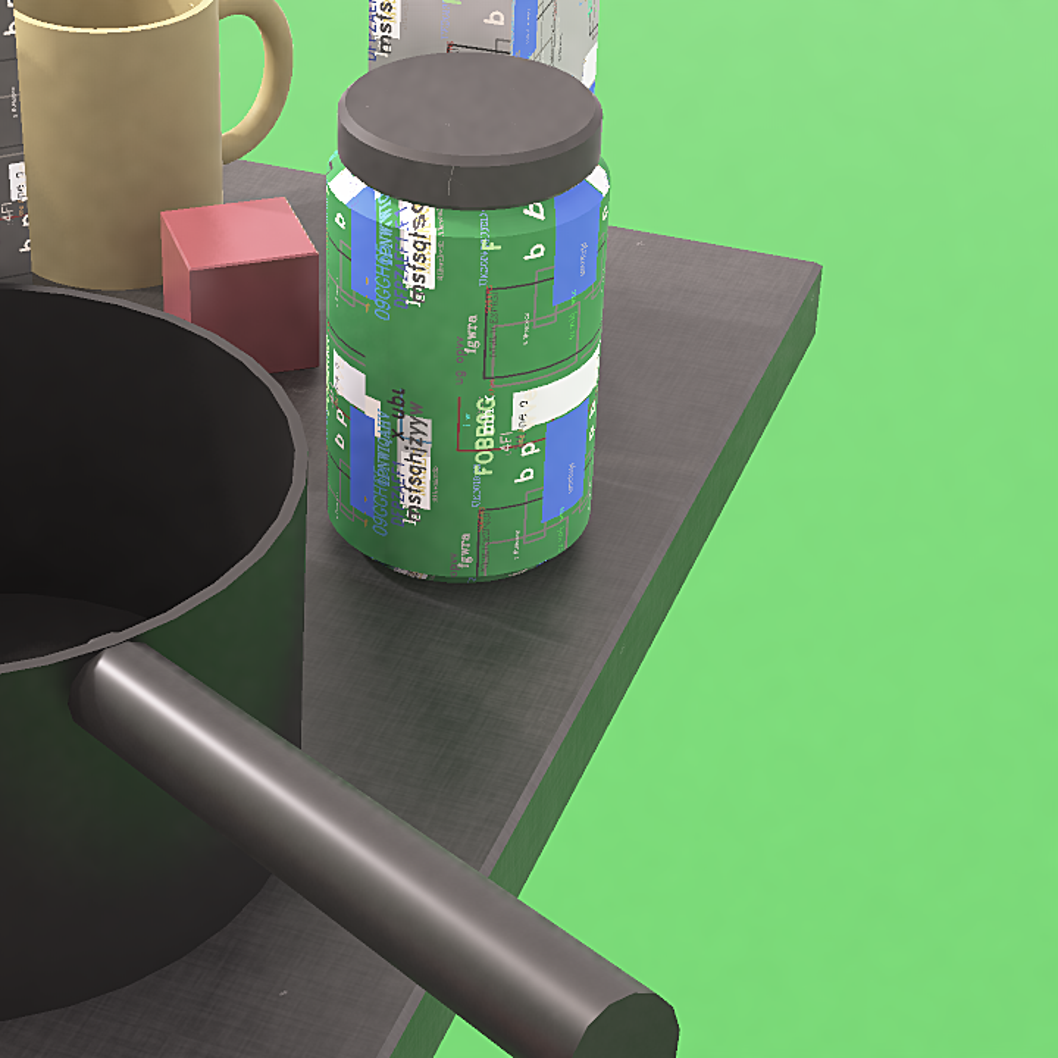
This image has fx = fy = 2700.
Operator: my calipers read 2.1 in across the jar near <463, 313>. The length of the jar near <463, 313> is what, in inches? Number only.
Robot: 4.1
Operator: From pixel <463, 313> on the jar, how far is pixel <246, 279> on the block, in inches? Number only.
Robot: 4.1
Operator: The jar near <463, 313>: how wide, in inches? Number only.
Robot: 2.1
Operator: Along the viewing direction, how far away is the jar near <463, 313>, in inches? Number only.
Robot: 19.9
